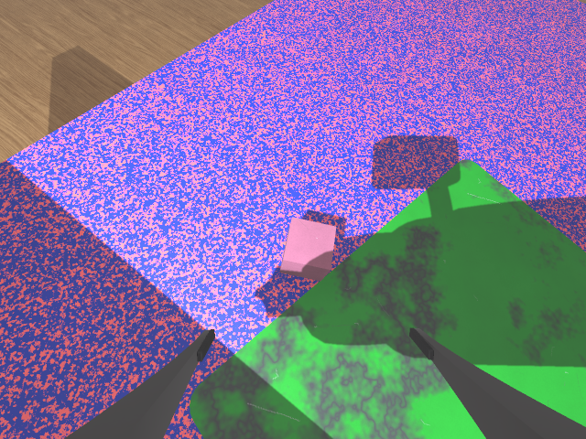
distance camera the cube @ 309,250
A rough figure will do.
~7 inches.
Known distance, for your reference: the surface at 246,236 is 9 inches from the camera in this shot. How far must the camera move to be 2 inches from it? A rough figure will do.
7 inches.
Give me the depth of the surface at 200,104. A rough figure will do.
~11 inches.
